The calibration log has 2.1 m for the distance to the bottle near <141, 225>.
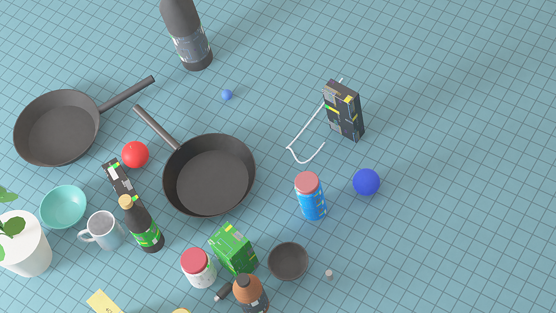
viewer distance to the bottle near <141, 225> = 2.1 m
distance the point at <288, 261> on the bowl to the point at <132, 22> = 0.86 m
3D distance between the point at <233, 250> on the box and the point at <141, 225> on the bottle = 0.23 m
